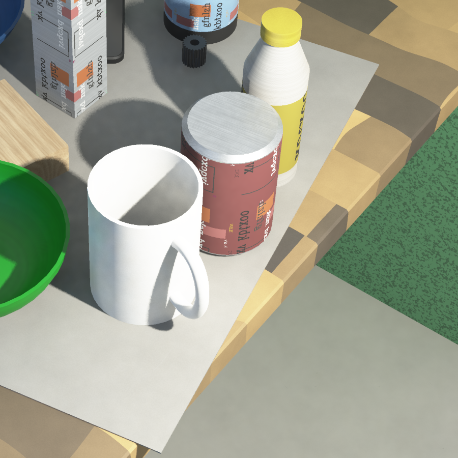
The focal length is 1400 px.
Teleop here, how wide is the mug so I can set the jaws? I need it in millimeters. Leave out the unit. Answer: 79
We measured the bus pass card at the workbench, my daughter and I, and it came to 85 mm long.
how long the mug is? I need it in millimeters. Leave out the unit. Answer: 133
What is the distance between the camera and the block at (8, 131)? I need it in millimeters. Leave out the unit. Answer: 1123
